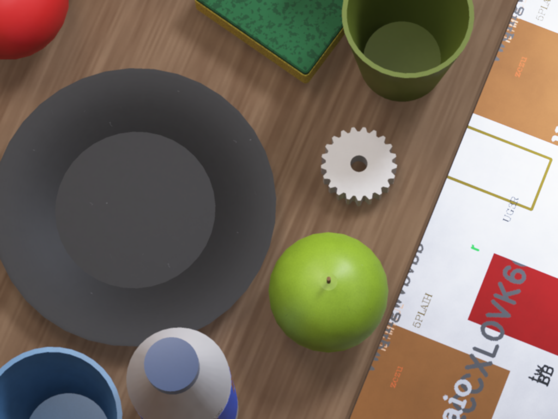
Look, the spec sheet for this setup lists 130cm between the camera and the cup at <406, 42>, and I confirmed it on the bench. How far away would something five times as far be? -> 650cm.
